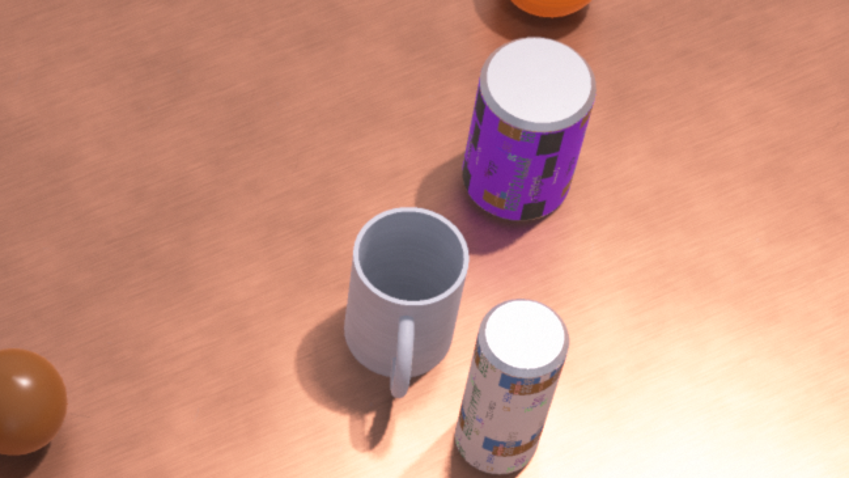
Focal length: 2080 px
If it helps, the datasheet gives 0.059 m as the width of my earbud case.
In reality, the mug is 0.07 m wide.
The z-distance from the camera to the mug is 1.36 m.
